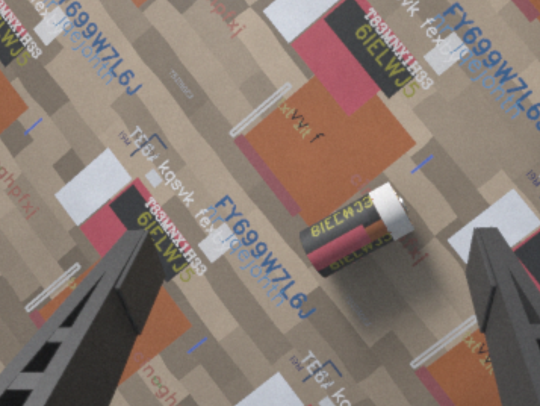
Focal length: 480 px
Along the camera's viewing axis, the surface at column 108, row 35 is 29 cm out.
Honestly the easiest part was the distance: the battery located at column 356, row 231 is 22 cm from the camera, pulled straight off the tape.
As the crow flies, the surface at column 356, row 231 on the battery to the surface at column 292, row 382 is 9 cm.
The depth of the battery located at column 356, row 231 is 22 cm.
